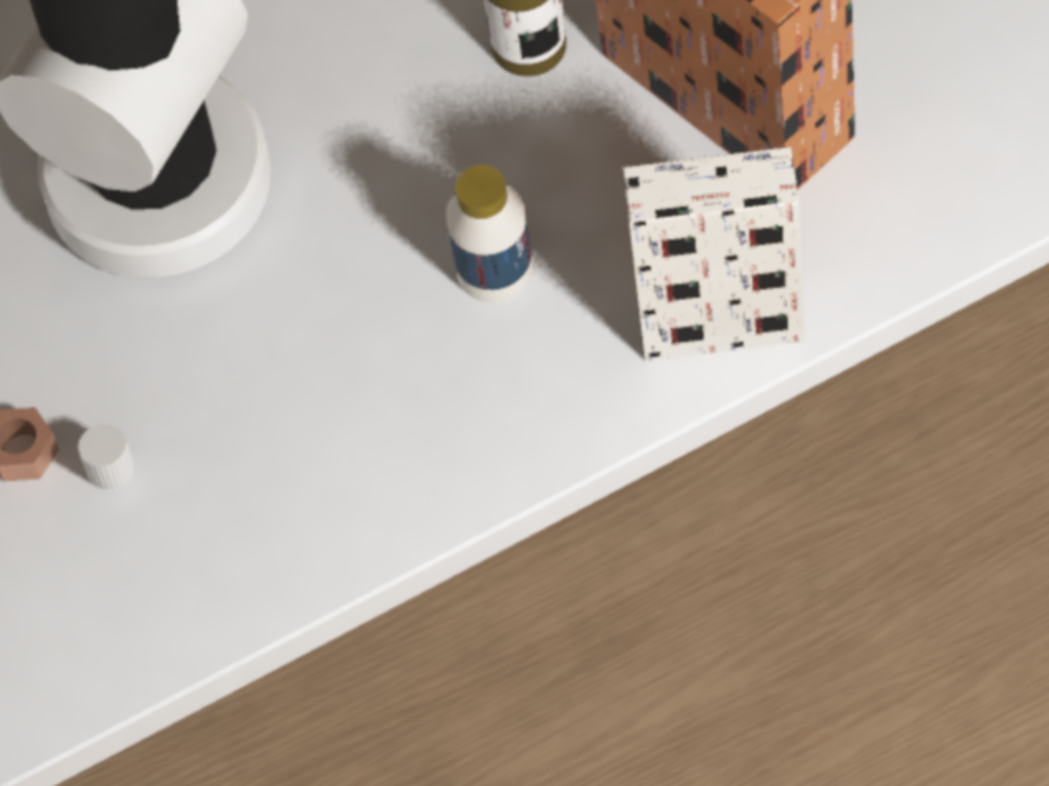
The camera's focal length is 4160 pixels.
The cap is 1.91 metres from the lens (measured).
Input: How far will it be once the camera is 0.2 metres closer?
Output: 1.71 metres
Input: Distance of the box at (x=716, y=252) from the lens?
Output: 1.86 metres
